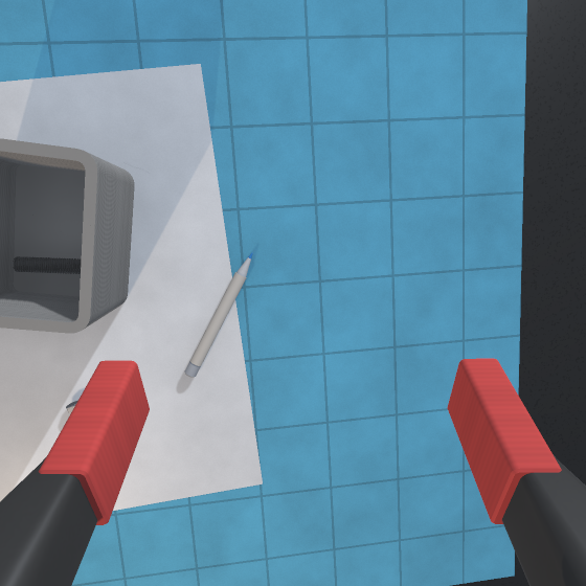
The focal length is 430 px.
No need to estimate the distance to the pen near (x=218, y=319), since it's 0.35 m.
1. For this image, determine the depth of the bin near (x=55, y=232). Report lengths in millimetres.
Along the camera's viewing axis, the bin near (x=55, y=232) is 333mm out.
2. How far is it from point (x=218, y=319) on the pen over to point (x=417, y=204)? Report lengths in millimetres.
The direct distance between point (x=218, y=319) on the pen and point (x=417, y=204) works out to 191mm.
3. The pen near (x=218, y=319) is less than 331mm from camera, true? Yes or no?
no
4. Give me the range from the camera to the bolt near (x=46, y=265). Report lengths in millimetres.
The depth of the bolt near (x=46, y=265) is 320mm.
